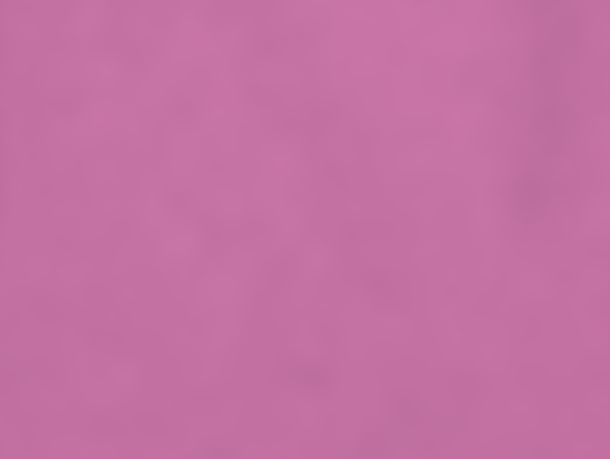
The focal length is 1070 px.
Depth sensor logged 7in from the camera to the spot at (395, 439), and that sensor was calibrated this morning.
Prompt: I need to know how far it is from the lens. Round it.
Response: 7in.

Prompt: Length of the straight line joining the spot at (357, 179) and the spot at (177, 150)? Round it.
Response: 1in.

